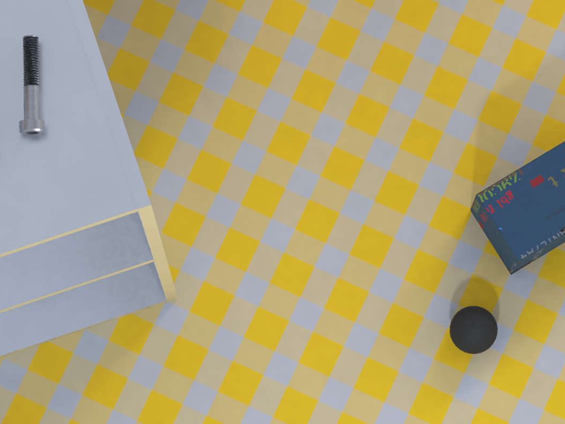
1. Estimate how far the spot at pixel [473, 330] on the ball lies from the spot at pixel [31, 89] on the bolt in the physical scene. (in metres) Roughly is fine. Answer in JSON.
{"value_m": 0.6}
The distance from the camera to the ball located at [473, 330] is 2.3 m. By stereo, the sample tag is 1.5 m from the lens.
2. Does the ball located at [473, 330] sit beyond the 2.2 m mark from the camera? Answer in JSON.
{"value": true}
